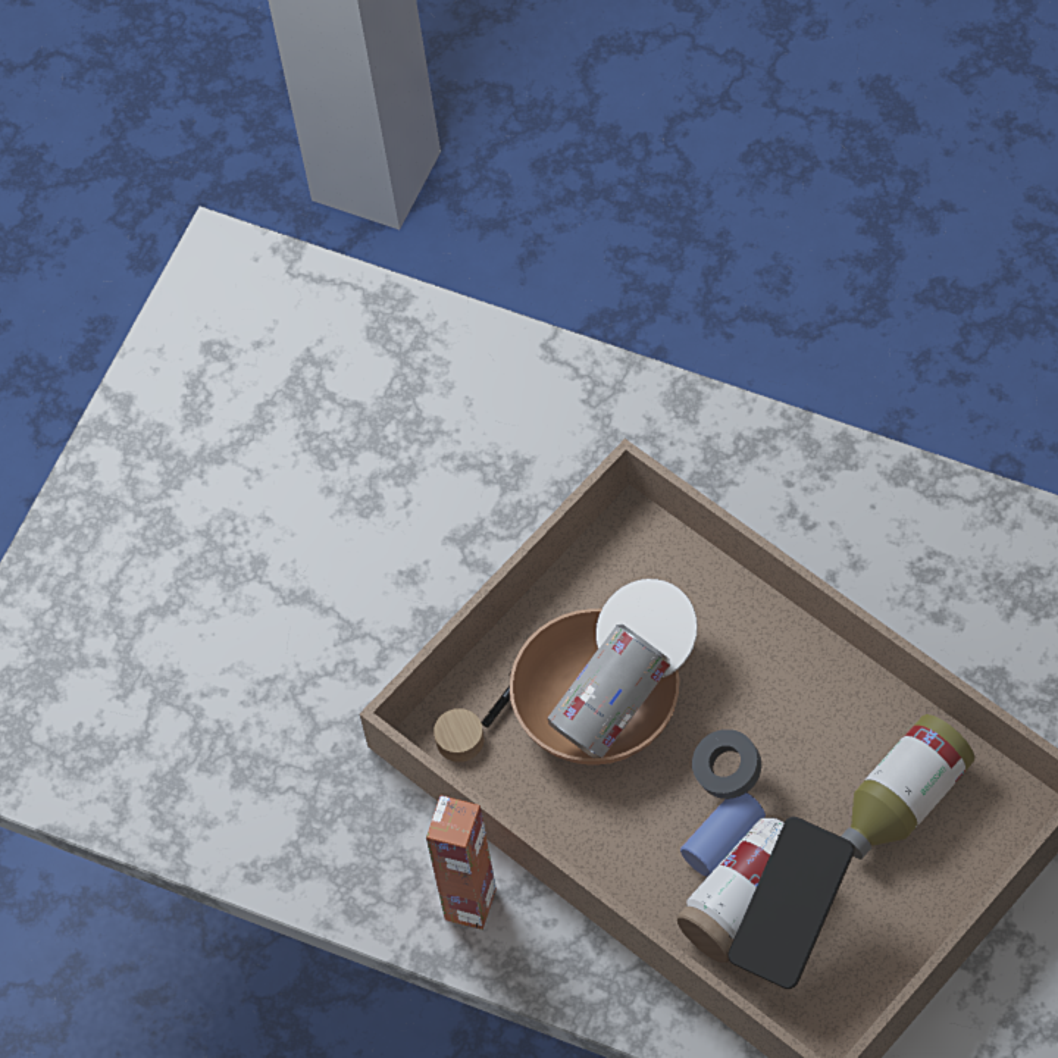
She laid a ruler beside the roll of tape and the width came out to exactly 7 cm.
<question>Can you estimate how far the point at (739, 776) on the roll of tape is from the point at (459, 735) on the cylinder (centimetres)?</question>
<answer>A straight line from the point at (459, 735) on the cylinder to the point at (739, 776) on the roll of tape would be 29 cm long.</answer>
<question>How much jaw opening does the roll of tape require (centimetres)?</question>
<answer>The roll of tape has a width of 7 cm.</answer>
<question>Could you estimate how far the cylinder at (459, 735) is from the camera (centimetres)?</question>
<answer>The depth at the cylinder at (459, 735) is 385 cm.</answer>
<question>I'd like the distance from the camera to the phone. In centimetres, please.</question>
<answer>The depth at the phone is 368 cm.</answer>
